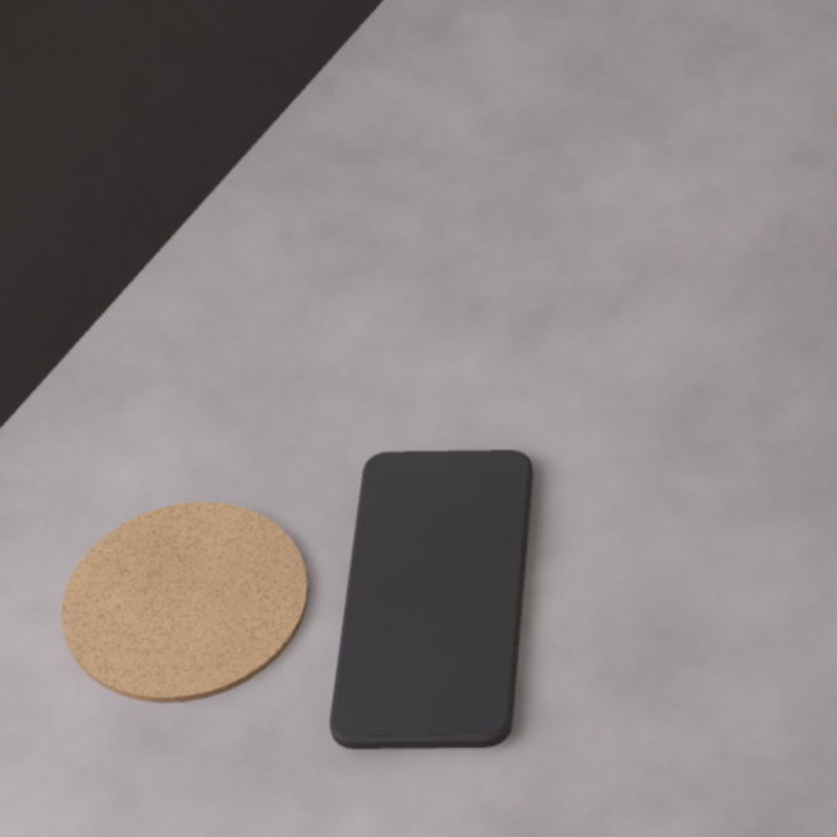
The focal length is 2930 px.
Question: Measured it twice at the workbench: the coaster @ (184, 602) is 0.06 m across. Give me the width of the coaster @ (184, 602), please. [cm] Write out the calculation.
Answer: Real size ~ 6.0 cm (given)
So the width is 6.0 cm.
